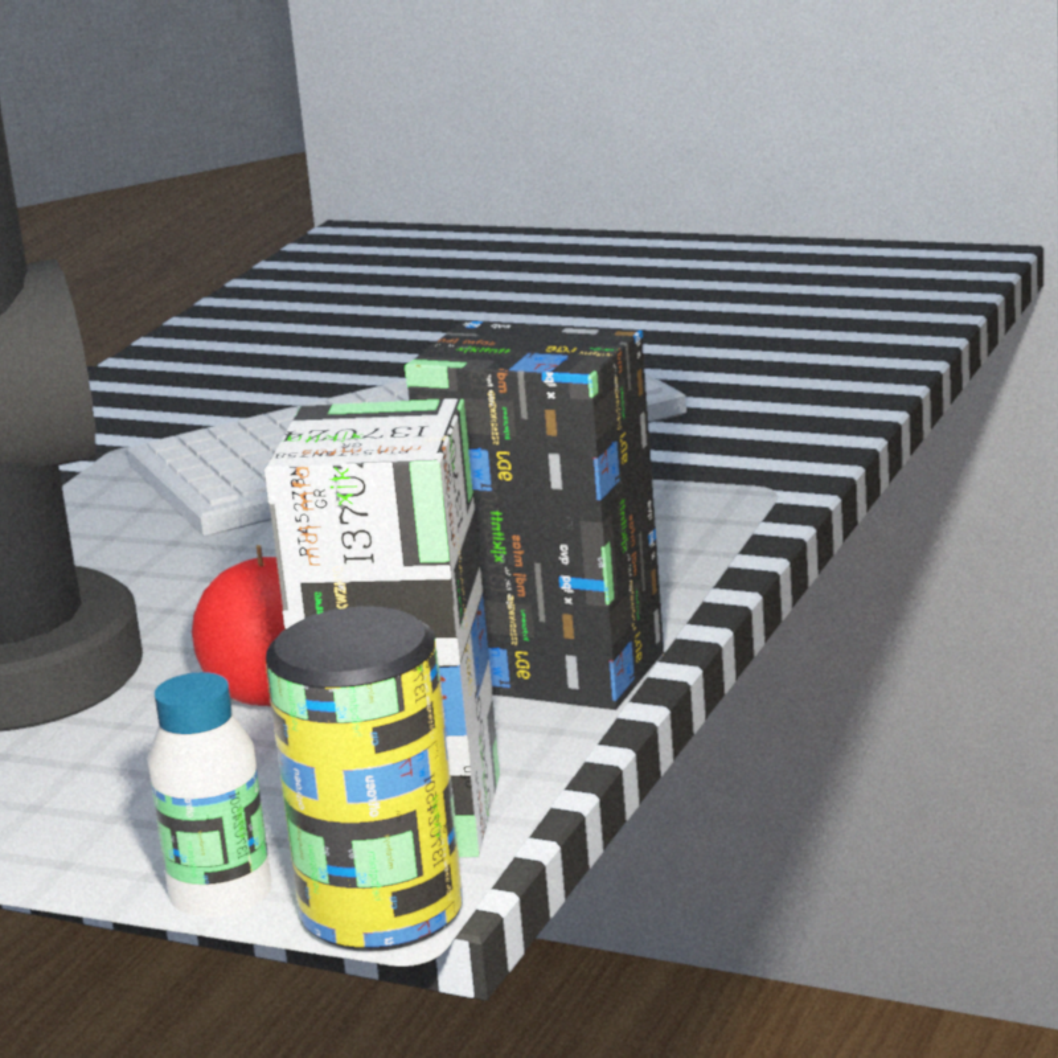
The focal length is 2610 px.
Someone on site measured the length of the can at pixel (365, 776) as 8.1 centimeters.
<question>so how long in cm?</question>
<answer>8.1</answer>
